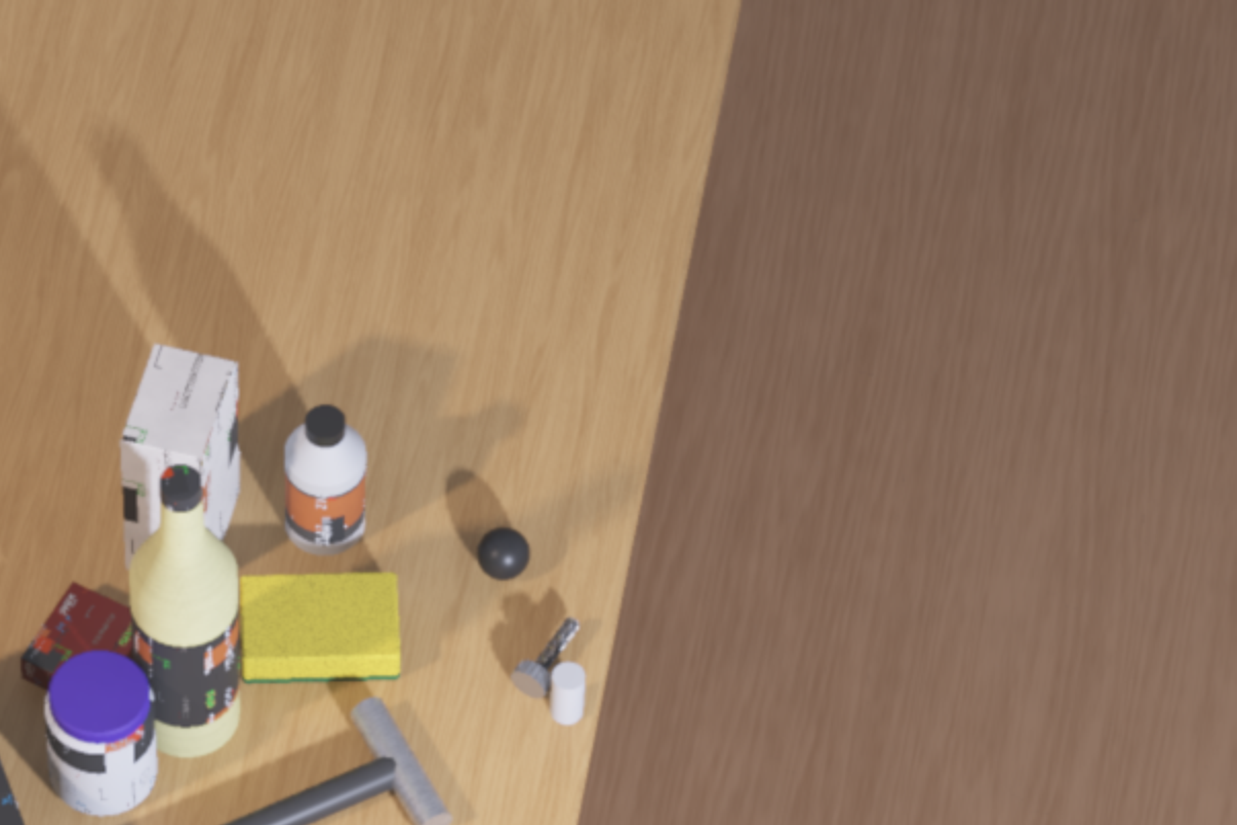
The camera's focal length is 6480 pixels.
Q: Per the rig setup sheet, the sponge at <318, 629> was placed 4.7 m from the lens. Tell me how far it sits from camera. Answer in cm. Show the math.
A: Distance = 470.0 cm, as given
No estimate is needed, so the answer is 470.0 cm.
